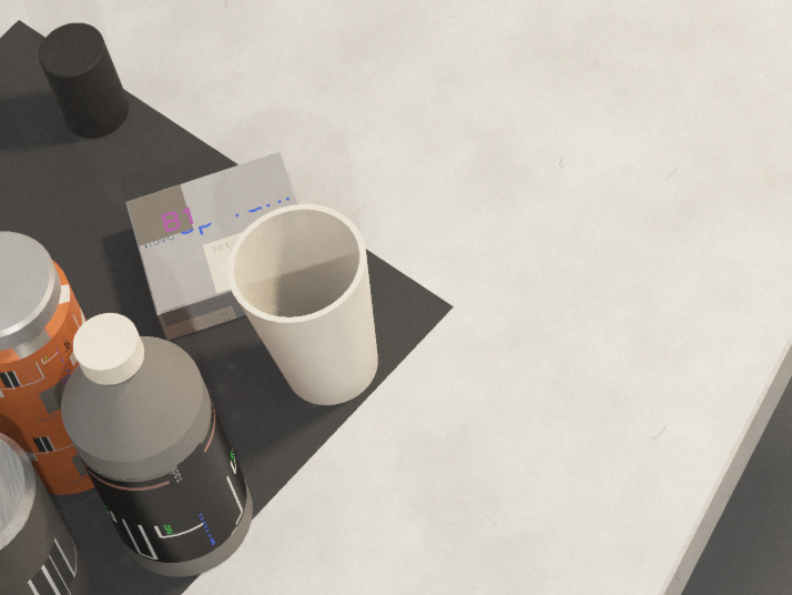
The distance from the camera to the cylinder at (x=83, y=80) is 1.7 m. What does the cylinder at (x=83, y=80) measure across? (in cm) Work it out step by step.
Distance = 170.0 cm (as stated)
Edge pixels: (53, 93), (114, 67)
Span in the image = √((114 − 53)² + (93 − 67)²) = 66 px
Focal length ≈ 3050 px
Physical span = distance × span in the image ÷ focal length = 170.0 × 66 ÷ 3050 = 3.7 cm
